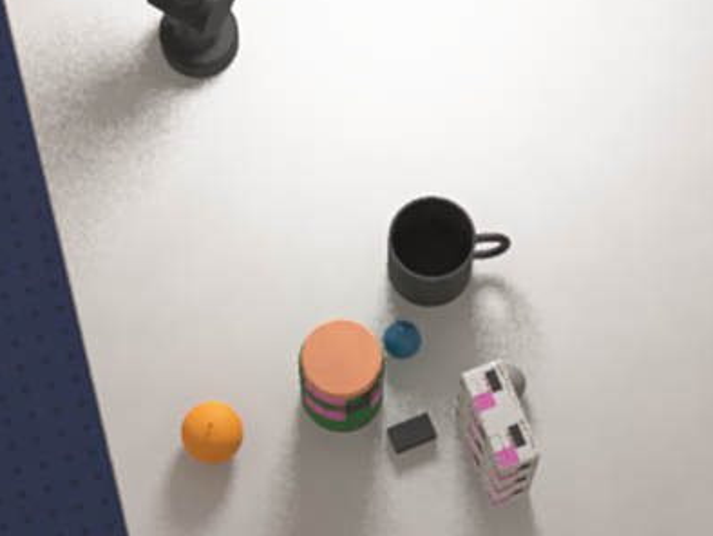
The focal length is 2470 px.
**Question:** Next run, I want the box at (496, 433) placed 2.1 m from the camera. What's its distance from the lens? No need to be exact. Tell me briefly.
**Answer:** The camera is separated from the box at (496, 433) by 2.3 m.

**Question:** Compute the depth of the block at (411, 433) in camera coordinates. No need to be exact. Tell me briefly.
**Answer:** The camera sees the block at (411, 433) at a depth of 2.4 m.

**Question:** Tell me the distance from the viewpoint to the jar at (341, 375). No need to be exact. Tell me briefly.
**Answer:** Relative to the camera, the jar at (341, 375) sits at a depth of 2.3 m.

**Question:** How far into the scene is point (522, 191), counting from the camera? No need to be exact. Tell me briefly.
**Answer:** The camera sees point (522, 191) at a depth of 2.5 m.

